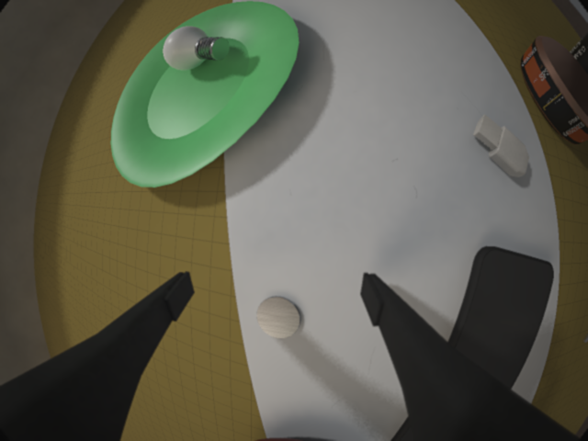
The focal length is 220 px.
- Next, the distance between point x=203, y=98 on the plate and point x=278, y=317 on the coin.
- 0.14 m
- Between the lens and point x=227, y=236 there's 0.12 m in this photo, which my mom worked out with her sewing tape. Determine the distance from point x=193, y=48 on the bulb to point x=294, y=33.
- 0.07 m
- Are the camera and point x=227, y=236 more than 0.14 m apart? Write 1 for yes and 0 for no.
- 0
